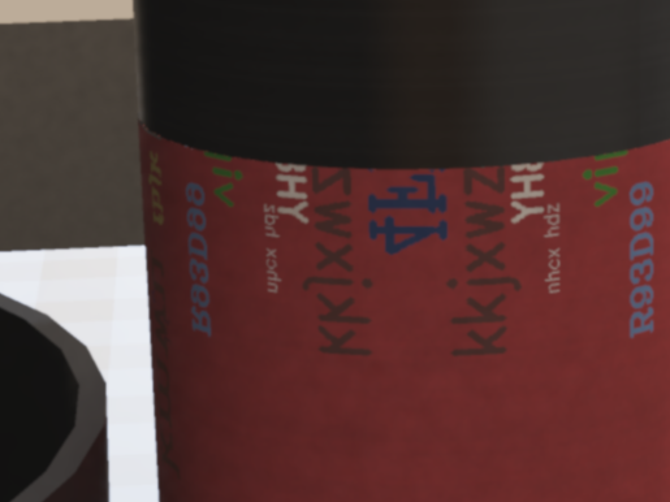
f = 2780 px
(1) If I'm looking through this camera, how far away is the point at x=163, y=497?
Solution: 32 cm
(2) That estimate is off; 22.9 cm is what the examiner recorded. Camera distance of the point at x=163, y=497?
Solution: 22.9 cm
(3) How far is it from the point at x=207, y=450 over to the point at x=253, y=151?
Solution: 2.6 cm
